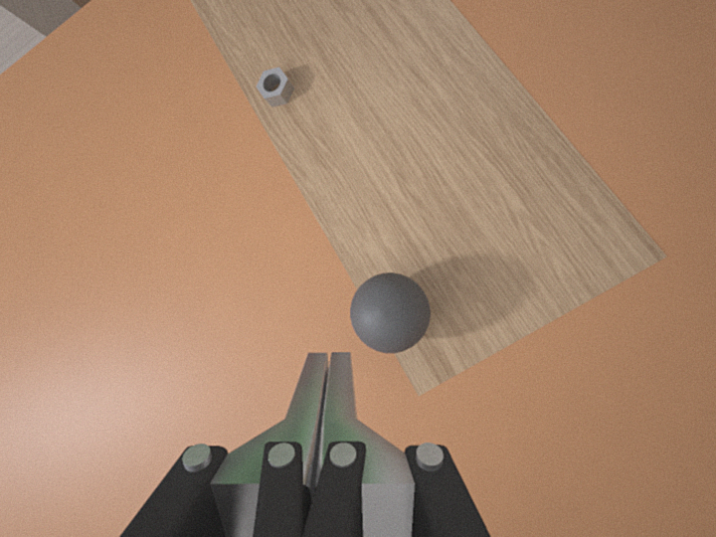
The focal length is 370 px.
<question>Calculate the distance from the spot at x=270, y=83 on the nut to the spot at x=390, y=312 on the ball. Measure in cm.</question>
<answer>29.3 centimeters</answer>
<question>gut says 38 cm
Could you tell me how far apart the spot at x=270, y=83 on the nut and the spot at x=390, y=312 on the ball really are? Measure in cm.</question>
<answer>29.3 centimeters</answer>
